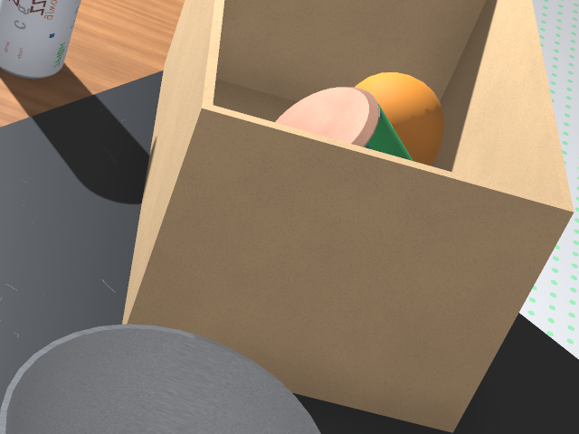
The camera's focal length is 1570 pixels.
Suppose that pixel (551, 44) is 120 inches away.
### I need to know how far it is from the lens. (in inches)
120 inches

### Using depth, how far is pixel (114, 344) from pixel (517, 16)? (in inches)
14 inches

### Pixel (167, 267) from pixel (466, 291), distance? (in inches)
6.4 inches

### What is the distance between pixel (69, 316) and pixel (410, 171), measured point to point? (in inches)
8.7 inches

